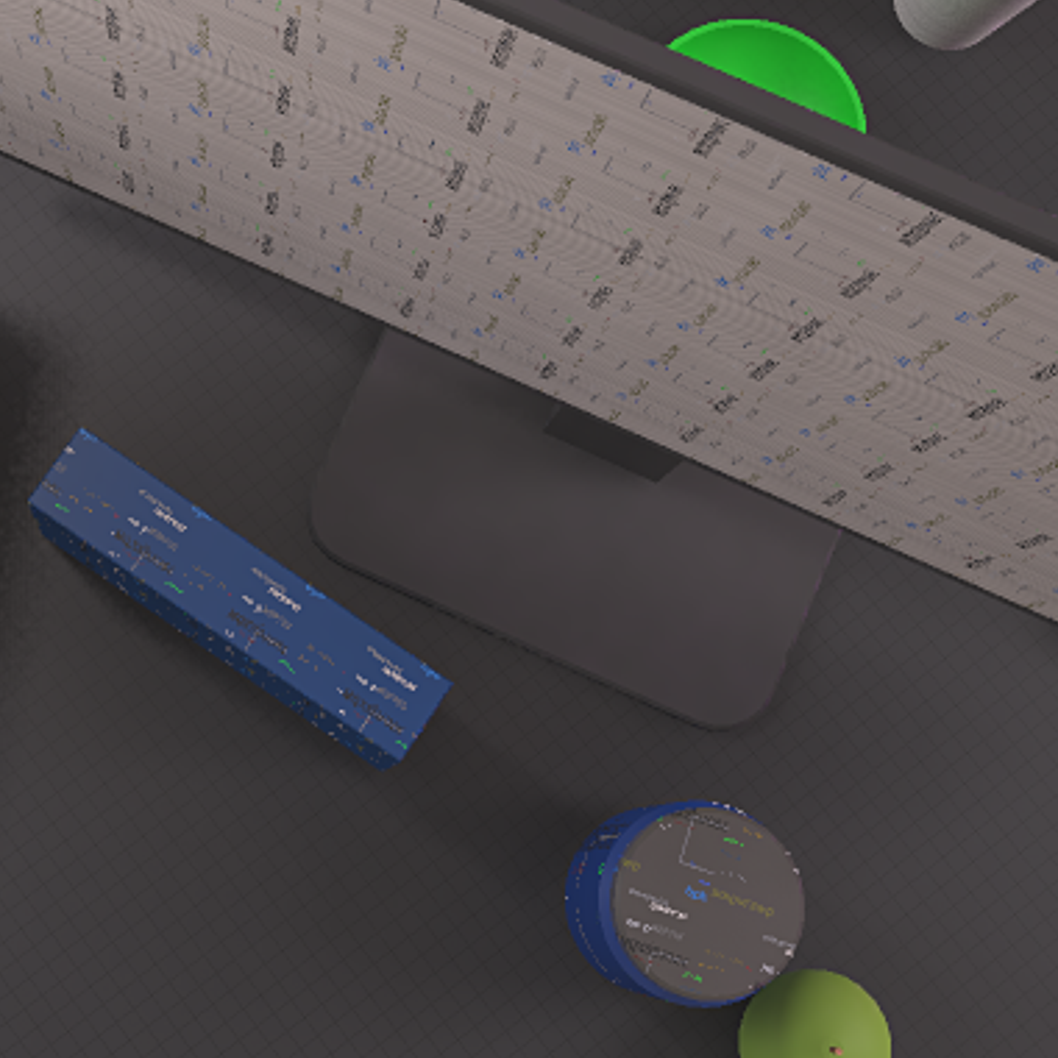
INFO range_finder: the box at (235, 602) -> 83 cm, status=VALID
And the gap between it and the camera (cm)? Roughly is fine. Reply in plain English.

The box at (235, 602) sits 83 cm from the camera.

